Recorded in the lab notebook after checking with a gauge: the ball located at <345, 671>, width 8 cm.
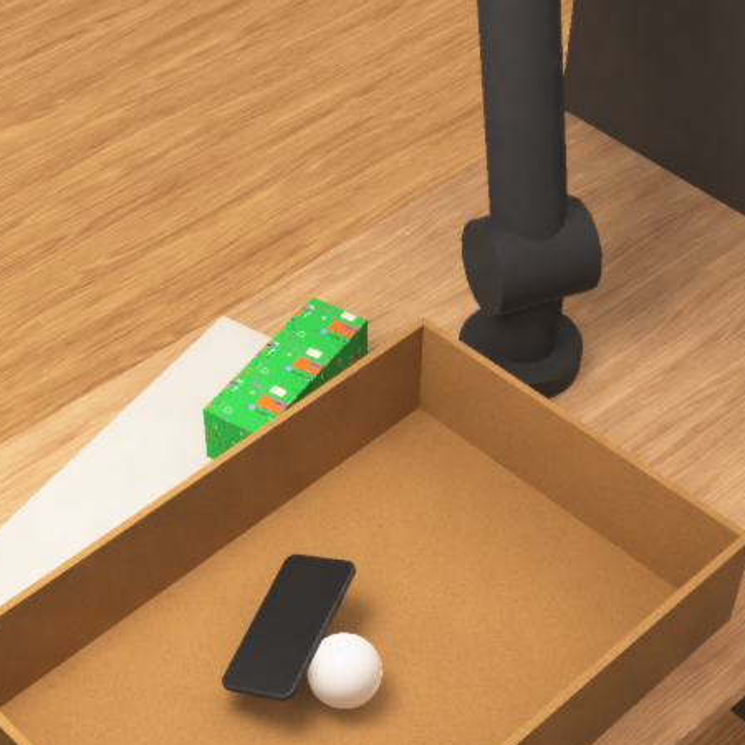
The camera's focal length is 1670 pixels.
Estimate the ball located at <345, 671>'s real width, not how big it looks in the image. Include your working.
True size ~ 8.0 cm (given)
No estimate is needed, so the answer is 8.0 cm.
